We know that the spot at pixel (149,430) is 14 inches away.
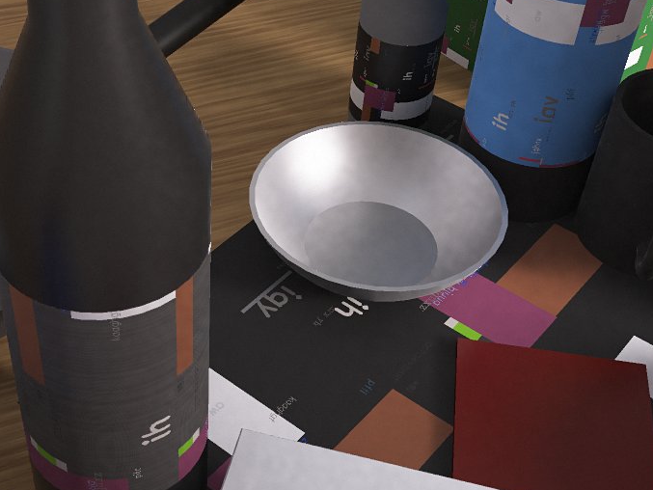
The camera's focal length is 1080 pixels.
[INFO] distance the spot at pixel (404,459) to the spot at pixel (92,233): 8.1 inches
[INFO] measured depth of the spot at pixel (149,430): 14 inches
